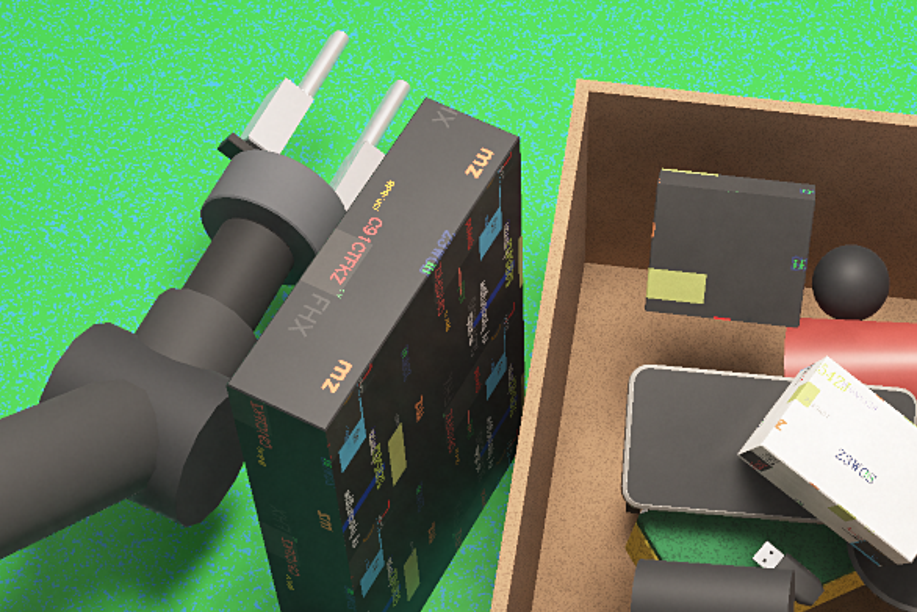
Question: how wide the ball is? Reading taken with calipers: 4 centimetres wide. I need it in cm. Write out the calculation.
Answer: Real span ≈ 4.0 cm (given)
No estimate is needed, so the answer is 4.0 cm.
